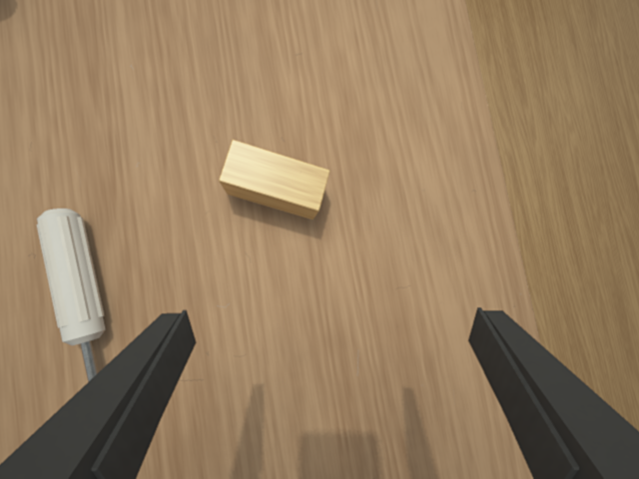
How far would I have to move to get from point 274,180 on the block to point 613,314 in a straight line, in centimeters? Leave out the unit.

134.4

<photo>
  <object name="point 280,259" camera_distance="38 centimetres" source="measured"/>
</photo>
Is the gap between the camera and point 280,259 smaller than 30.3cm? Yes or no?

No.

